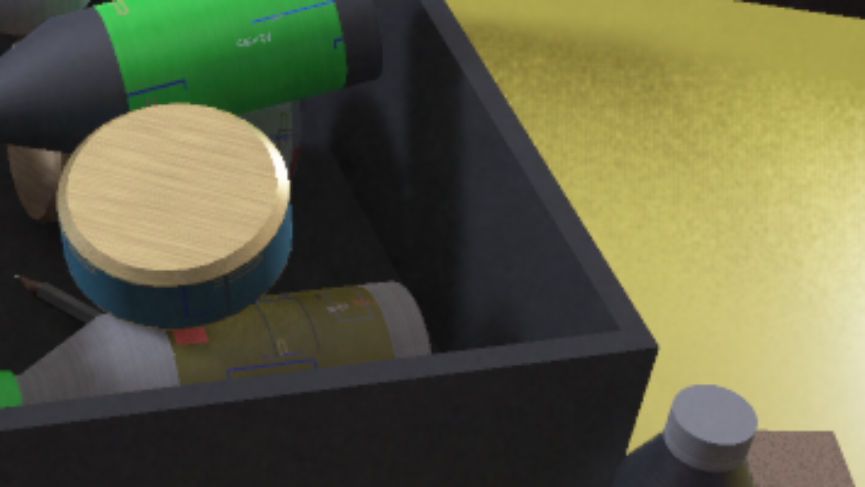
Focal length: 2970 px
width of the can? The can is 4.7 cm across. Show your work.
Actual span = 4.7 cm (given)
Answer: 4.7 cm
